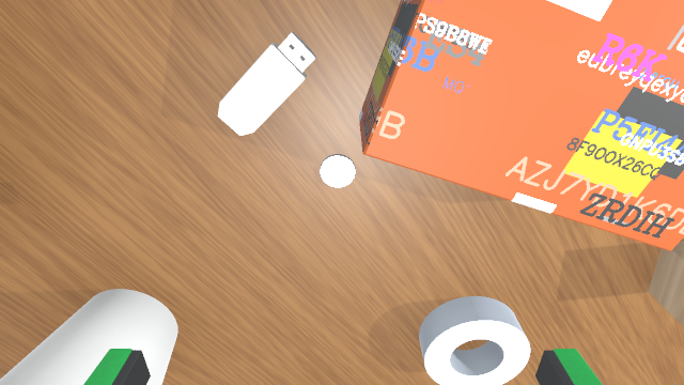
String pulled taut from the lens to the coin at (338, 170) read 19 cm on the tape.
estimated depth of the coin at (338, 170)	19 cm
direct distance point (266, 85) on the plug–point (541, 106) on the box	10.9 cm
